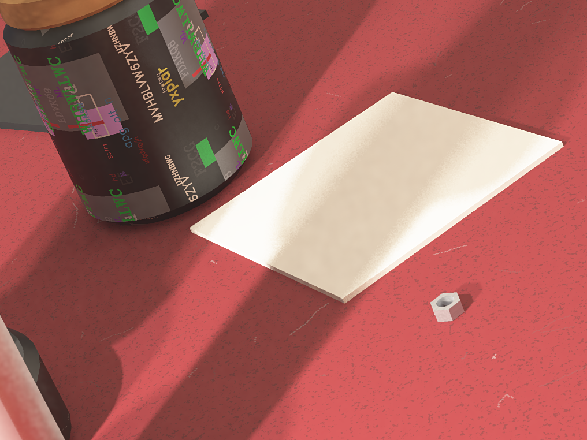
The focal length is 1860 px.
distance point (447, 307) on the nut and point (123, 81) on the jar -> 17.8 cm
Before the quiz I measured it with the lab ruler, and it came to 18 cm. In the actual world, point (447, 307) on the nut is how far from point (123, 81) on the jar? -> It comes to 18 cm.
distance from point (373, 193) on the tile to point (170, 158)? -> I get 8.8 cm.
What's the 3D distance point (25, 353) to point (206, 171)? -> 14.7 cm
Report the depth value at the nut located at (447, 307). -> 63 cm from the camera.
